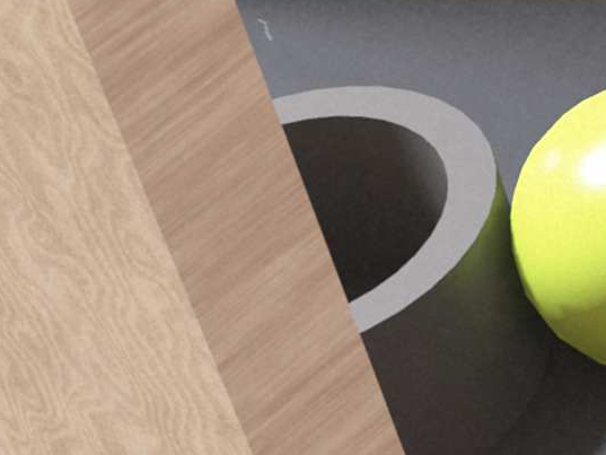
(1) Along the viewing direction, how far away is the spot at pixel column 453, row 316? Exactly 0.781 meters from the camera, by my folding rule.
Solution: The spot at pixel column 453, row 316 is at a depth of 0.781 meters.
